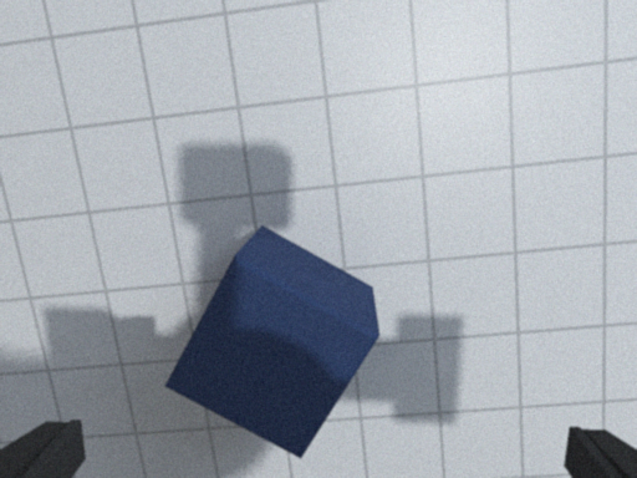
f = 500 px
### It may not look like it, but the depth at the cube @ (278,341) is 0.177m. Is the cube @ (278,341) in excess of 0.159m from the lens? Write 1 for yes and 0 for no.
1

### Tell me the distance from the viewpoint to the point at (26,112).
About 0.224m

